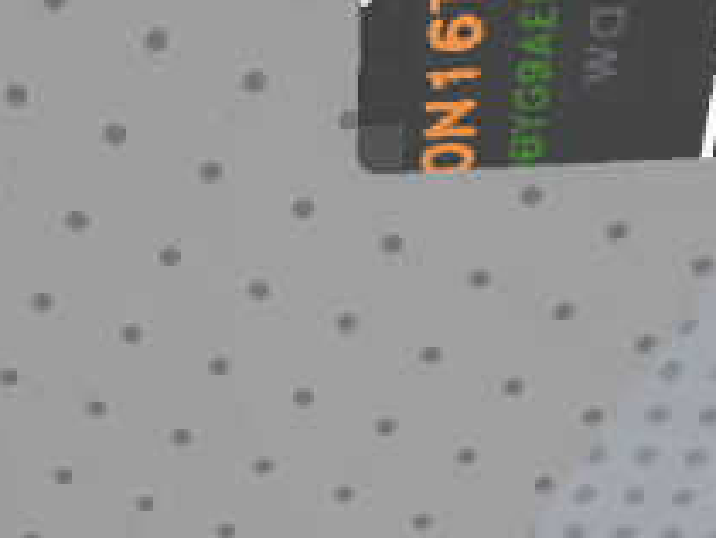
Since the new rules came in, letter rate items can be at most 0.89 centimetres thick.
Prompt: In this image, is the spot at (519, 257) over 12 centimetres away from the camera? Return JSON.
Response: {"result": true}

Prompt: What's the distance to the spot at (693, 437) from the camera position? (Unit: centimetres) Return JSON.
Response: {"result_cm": 20.2}

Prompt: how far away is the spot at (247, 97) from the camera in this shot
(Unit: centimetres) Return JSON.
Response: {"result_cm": 16.3}

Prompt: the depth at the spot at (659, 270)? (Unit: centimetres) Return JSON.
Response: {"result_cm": 18.6}

